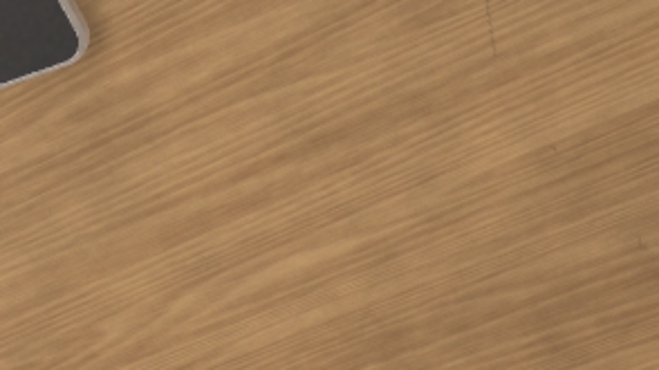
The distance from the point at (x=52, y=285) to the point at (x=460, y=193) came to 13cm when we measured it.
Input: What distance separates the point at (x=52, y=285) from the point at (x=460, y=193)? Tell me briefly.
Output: Based on your figure, 13cm.
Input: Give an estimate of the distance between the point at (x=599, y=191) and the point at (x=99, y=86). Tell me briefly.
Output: 14.5cm
